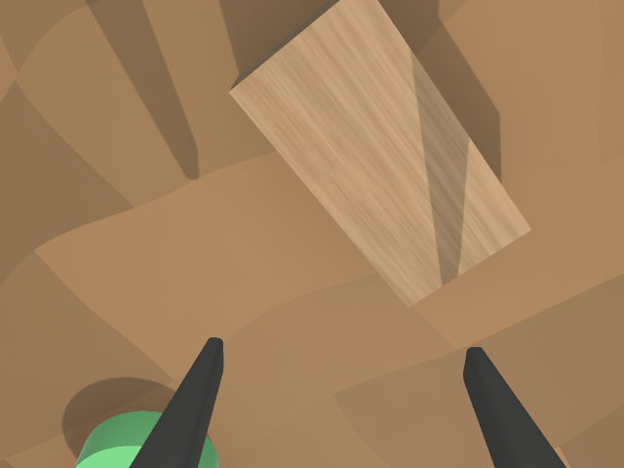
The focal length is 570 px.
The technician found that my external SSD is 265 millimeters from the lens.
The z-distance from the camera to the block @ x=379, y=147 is 160 millimeters.
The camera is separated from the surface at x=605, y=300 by 216 millimeters.
